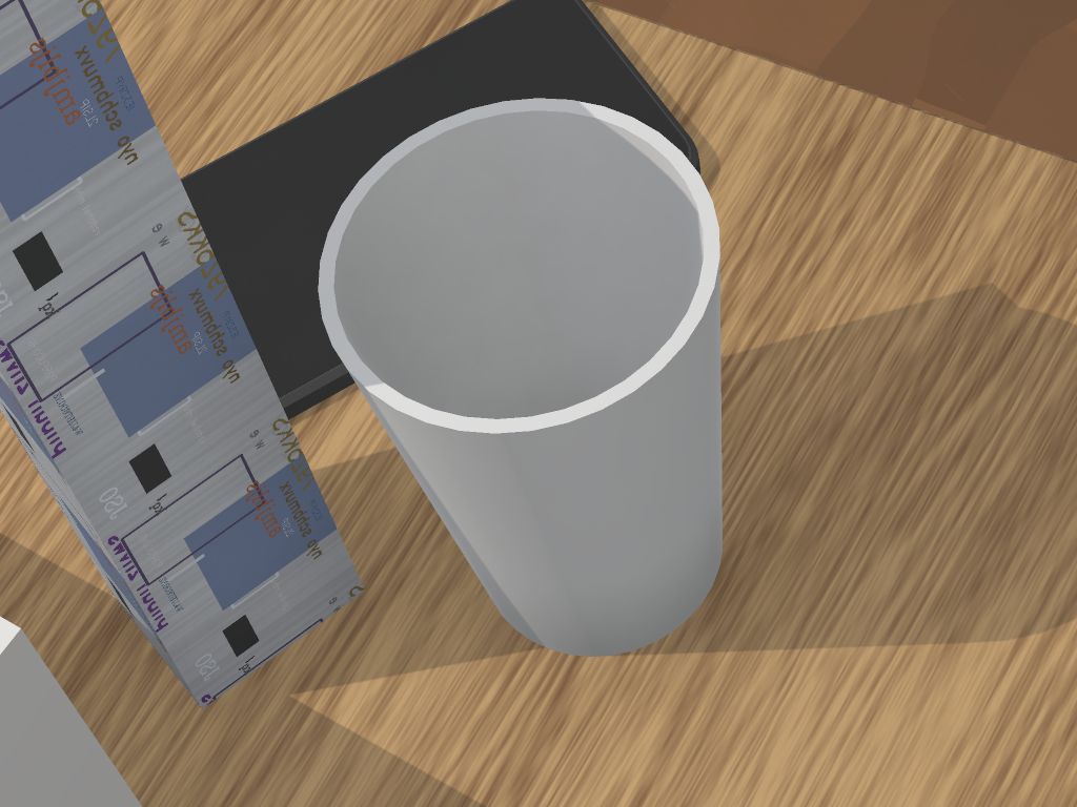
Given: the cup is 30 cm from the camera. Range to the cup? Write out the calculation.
Distance from the camera ≈ 30.0 cm (given)
Answer: 30.0 cm
